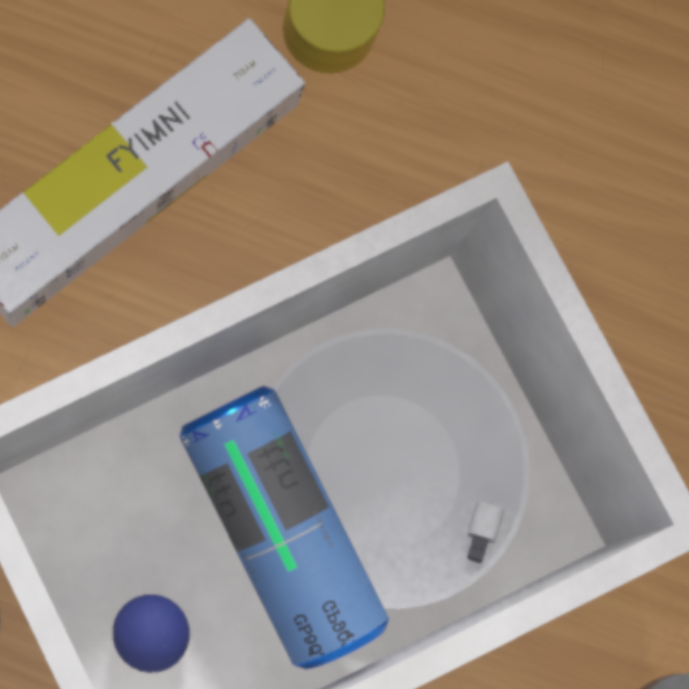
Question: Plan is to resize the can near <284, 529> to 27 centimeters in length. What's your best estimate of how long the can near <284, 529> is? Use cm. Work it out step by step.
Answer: Depth ≈ 88.2 cm
Edge pixels: (222, 405), (347, 654)
Size in the image = √((347 − 222)² + (654 − 405)²) = 279 px
Focal length ≈ 1830 px
Actual size = depth × size in the image / focal length = 88.2 × 279 / 1830 = 13.4 cm
